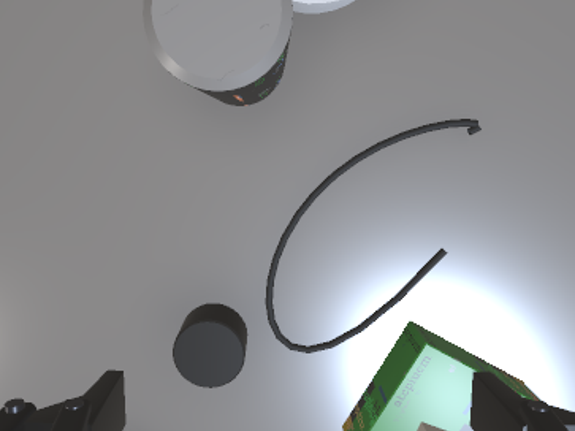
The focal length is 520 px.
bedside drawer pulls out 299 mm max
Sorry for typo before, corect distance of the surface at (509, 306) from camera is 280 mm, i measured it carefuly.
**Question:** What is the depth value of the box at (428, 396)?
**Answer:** Depth: 254 mm.

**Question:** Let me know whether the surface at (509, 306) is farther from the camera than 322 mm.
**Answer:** No

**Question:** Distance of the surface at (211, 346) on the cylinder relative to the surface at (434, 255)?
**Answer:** It comes to 123 mm.

